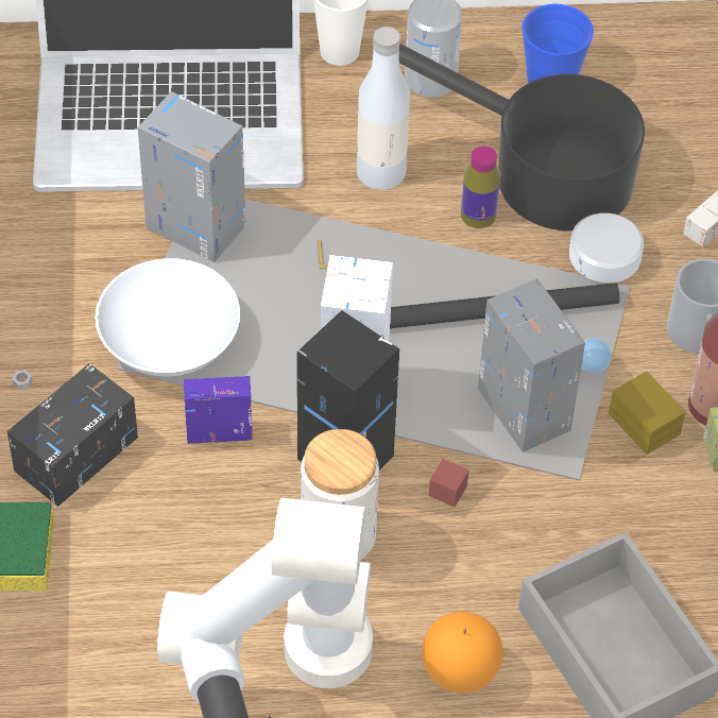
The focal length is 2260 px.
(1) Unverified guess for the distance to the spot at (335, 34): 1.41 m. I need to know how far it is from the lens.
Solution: 2.8 m
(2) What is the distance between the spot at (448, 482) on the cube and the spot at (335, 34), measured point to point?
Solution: 0.66 m
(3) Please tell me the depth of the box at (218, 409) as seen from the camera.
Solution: 2.45 m
